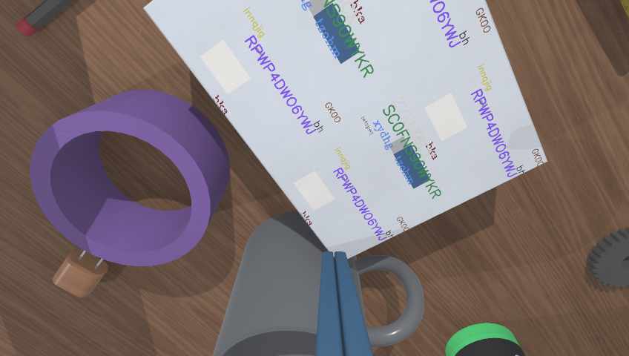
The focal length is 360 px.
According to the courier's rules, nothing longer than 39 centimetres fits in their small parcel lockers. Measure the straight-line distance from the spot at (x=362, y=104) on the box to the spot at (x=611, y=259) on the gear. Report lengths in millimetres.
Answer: 234
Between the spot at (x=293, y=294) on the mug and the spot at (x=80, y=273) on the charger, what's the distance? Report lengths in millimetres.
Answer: 178
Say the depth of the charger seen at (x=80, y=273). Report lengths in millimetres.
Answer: 261
